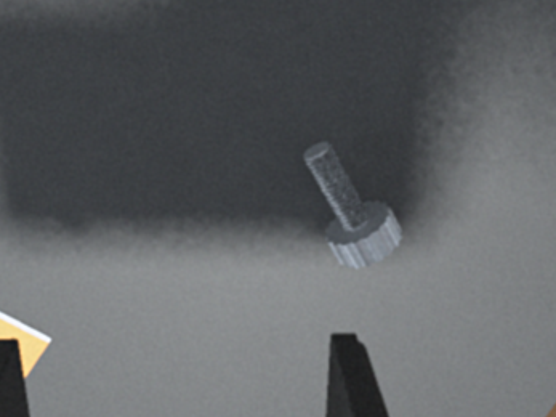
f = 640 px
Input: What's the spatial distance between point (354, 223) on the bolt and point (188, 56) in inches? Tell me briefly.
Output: 2.4 inches
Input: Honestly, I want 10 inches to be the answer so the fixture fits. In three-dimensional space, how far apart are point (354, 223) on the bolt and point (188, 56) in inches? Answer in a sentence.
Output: My estimate is 2.4 inches.
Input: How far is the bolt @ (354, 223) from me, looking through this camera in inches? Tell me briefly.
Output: About 6.8 inches from the camera.
